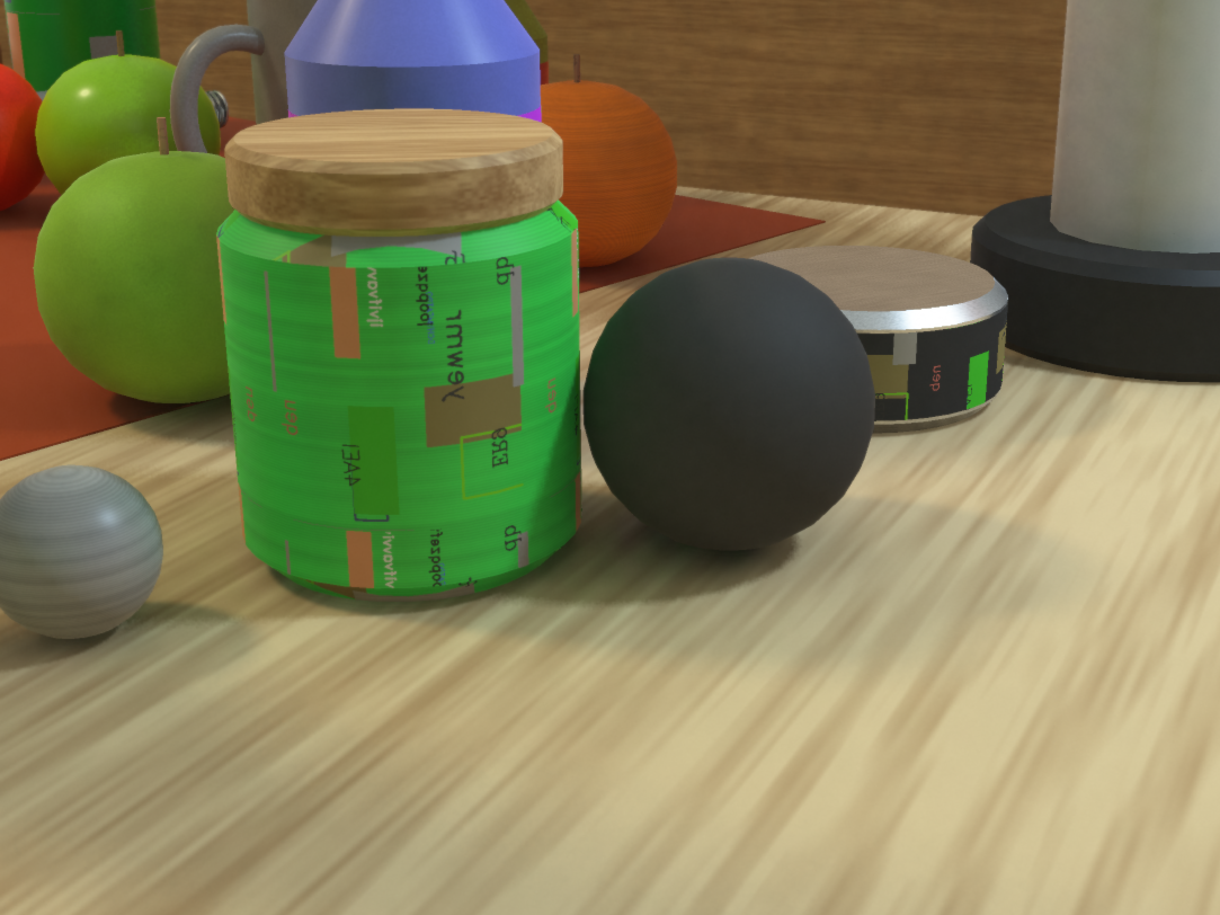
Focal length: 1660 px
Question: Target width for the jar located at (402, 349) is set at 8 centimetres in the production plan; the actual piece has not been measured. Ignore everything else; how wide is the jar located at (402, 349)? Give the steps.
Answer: Distance: about 35.9 cm
Edges: (227, 357), (580, 352)
Apparent size = sqrt((580 - 227)^2 + (357 - 352)^2) = 353 px
Real size = distance * apparent size / focal length = 35.9 * 353 / 1660 = 7.6 cm
